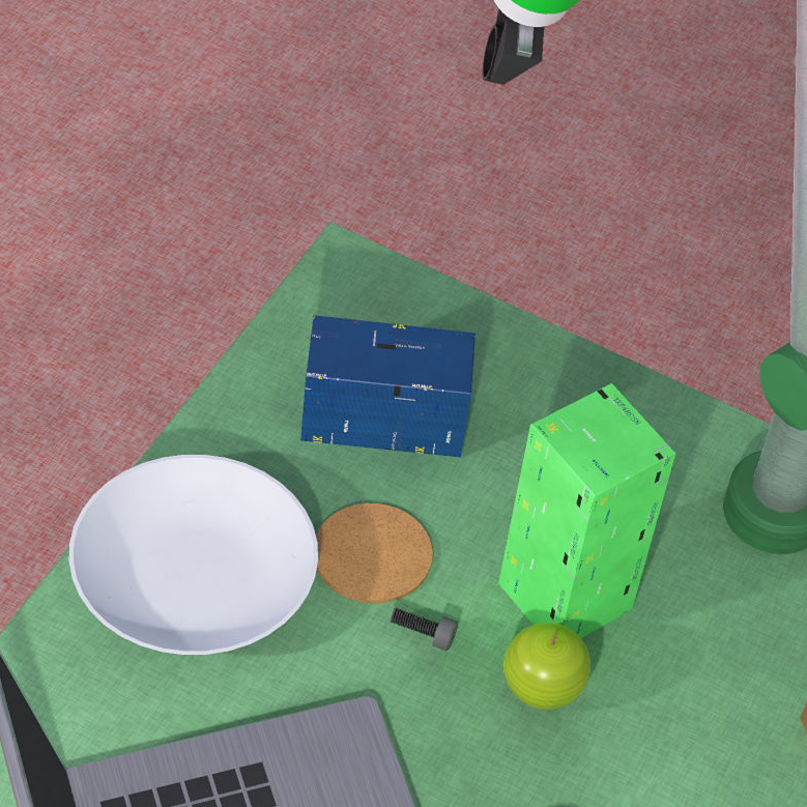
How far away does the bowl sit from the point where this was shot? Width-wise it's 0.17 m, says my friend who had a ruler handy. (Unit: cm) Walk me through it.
Real size = 17.0 cm, as given
Edges: (69, 554), (317, 554)
Apparent size = 317 - 69 = 248 px
Focal length ≈ 2390 px
Depth = focal length × real size / apparent size = 2390 × 17.0 / 248 = 163.8 cm
